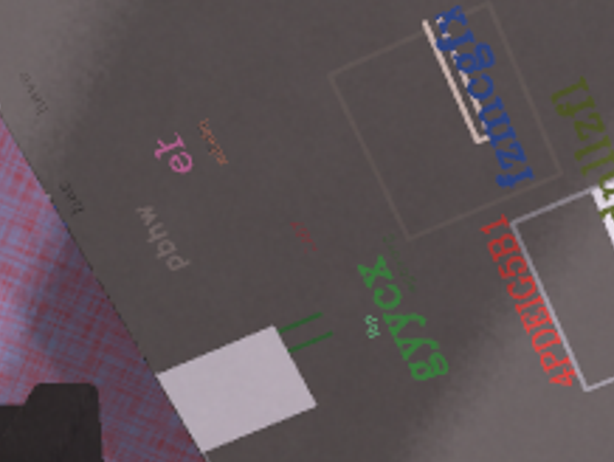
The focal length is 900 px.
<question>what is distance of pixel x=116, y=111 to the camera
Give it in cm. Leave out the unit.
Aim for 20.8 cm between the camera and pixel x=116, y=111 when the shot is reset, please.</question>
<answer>14.9</answer>
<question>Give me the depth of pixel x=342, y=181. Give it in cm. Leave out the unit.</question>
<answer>15.2</answer>
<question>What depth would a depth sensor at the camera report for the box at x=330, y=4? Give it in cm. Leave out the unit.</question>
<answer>14</answer>
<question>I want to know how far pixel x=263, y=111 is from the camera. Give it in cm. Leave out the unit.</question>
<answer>14.8</answer>
